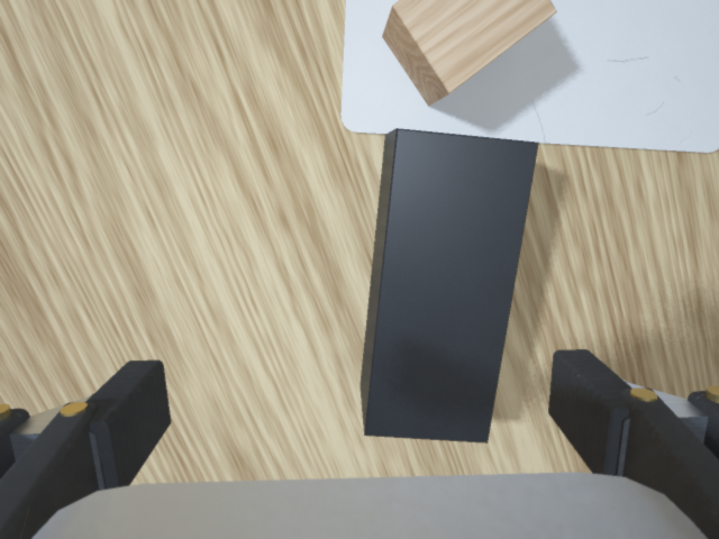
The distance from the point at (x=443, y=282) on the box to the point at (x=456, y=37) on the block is 4.4 inches.
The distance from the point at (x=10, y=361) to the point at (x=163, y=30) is 8.8 inches.
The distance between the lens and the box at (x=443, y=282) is 9.3 inches.
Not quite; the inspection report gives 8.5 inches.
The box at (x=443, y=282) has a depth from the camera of 8.5 inches.
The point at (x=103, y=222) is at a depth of 10.1 inches.
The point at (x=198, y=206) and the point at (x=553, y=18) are 8.2 inches apart.
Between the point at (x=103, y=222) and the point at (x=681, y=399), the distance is 10.4 inches.
